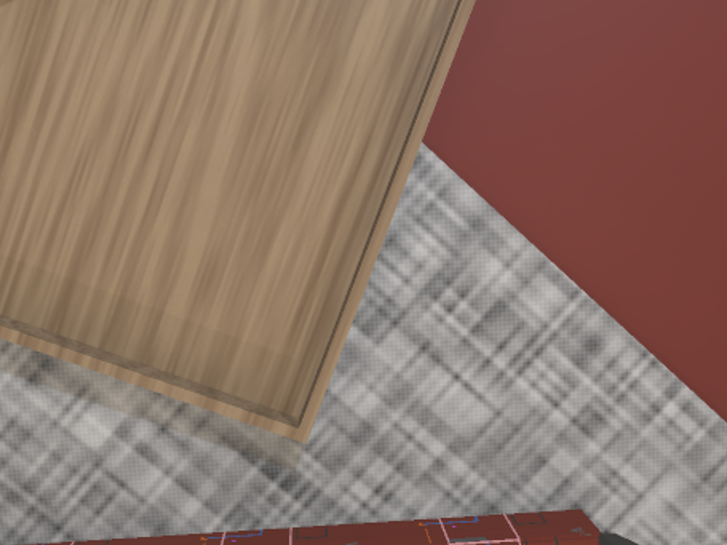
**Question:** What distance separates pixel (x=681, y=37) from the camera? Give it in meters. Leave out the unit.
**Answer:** 0.19

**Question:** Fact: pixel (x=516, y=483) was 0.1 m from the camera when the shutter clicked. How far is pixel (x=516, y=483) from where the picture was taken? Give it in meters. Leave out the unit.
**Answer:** 0.1

